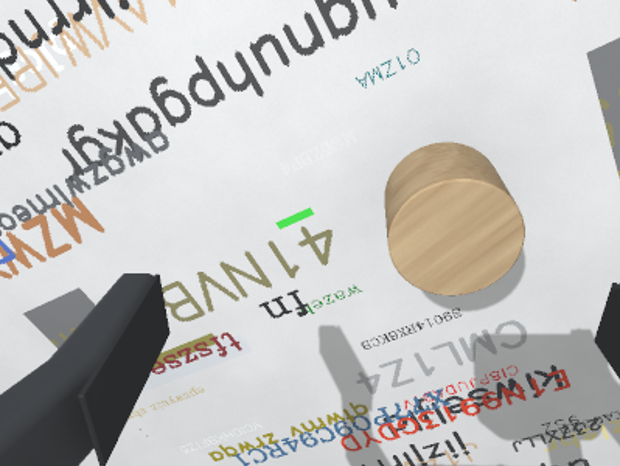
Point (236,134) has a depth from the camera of 18.7 cm.
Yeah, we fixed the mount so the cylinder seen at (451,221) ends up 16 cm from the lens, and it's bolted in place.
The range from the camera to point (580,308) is 21.4 cm.
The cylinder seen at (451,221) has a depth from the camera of 16 cm.
